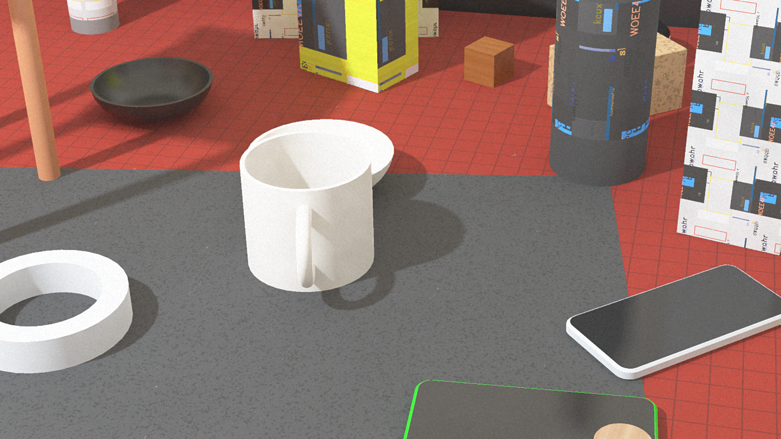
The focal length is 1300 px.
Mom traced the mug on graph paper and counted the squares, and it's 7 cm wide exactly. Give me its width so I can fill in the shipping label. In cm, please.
7 cm.
